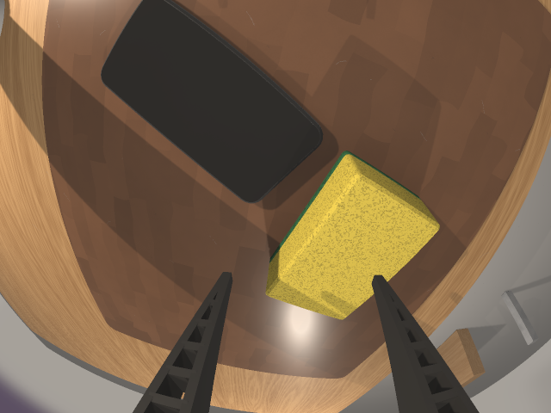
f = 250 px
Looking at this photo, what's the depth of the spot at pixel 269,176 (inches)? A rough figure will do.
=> 6 in.
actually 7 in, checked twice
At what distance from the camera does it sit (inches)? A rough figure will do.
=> 7 in.
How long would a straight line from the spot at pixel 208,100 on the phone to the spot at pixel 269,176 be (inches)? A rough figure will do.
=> 3 in.
